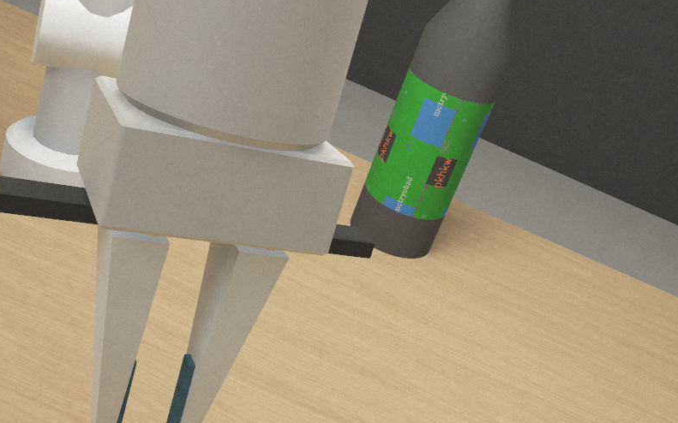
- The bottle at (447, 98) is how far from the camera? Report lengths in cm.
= 68.1
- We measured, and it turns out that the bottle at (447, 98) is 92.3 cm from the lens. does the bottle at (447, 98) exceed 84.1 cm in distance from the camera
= Yes
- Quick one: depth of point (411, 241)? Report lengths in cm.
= 100.3
